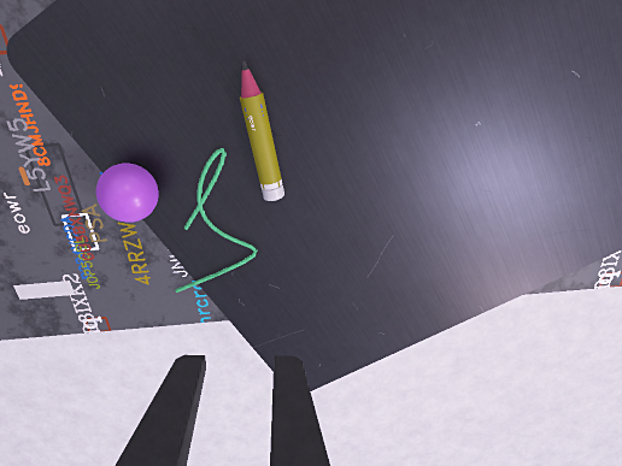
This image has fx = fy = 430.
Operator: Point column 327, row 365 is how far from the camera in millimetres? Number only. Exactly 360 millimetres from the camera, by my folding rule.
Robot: 360
